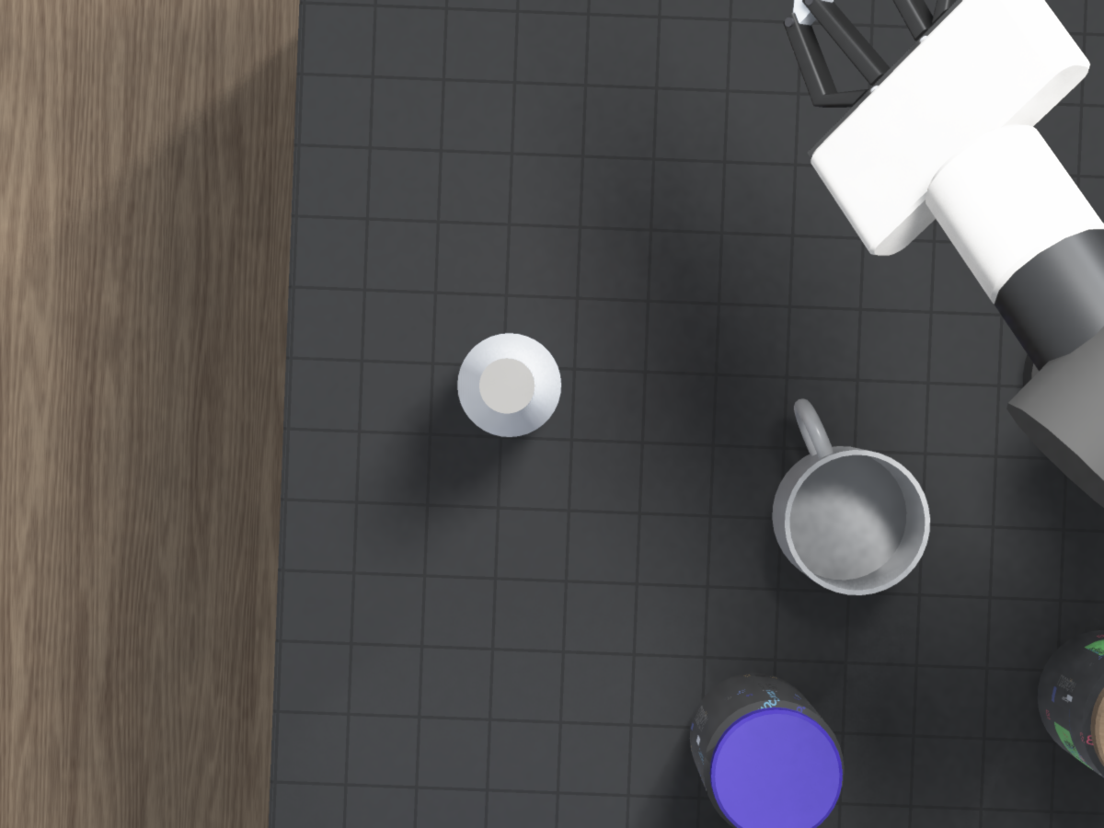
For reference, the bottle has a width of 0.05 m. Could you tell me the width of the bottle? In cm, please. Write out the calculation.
Real span ≈ 5.0 cm (as stated)
Answer: 5.0 cm
